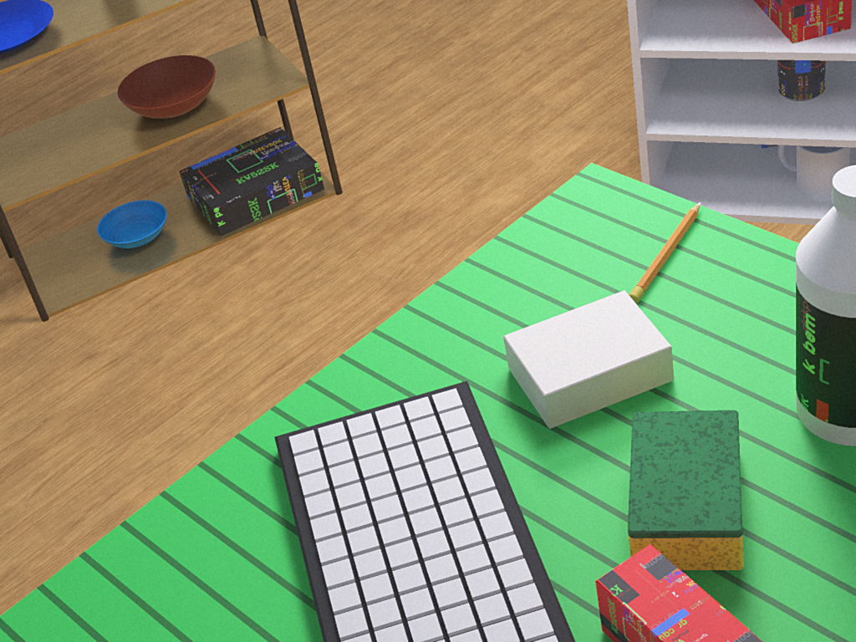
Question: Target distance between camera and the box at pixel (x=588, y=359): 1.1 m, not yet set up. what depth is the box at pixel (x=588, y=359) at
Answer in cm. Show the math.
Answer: Actual size ≈ 9.4 cm
Edges: (520, 384), (657, 331)
Size in the image = √((657 - 520)² + (384 - 331)²) = 147 px
Focal length ≈ 1460 px
Depth = focal length × actual size / size in the image = 1460 × 9.4 / 147 = 93.4 cm
